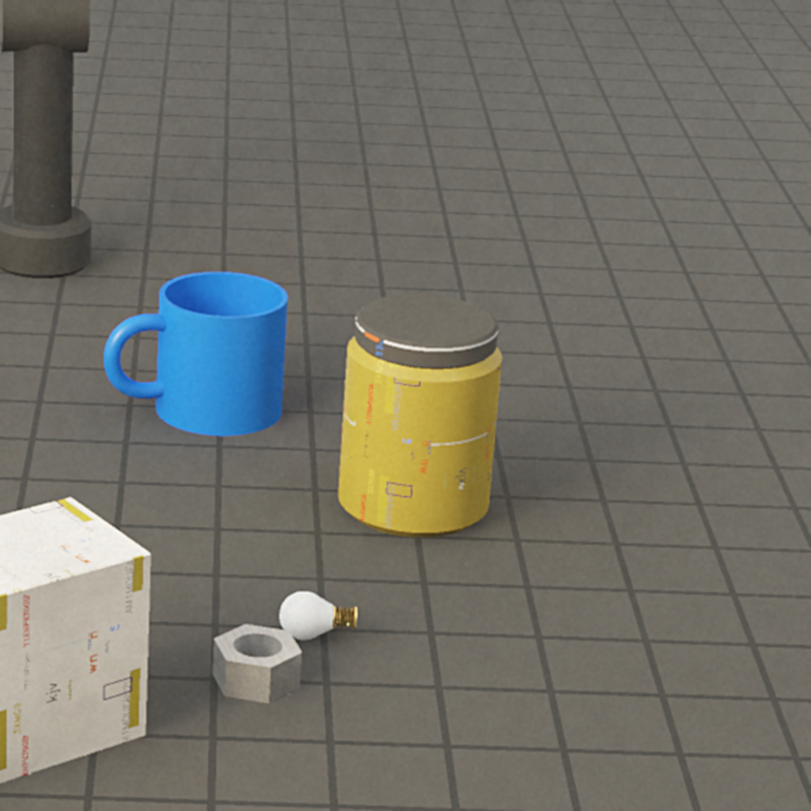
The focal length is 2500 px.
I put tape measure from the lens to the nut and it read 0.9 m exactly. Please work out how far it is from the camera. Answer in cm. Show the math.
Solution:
Depth = 90.0 cm (as stated)
Answer: 90.0 cm
